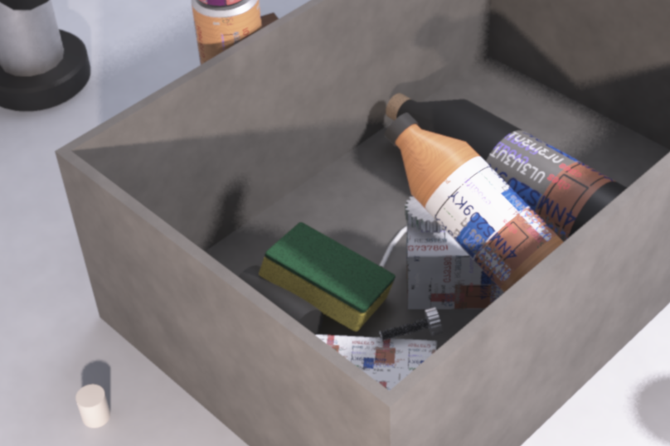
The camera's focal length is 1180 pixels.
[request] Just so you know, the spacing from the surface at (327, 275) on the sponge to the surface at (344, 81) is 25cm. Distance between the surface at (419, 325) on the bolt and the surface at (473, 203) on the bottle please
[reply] Around 12.2cm.
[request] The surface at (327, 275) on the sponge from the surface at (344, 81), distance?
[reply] 25cm.
